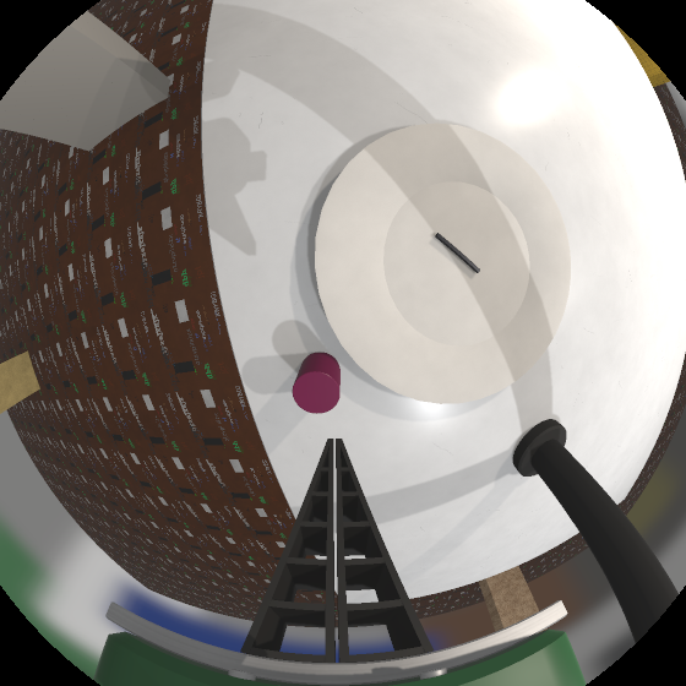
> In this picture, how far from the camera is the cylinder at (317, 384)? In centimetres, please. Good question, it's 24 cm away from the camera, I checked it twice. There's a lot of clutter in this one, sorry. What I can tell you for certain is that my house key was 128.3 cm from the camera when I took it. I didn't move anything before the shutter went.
24
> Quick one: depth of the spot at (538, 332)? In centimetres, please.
26.9
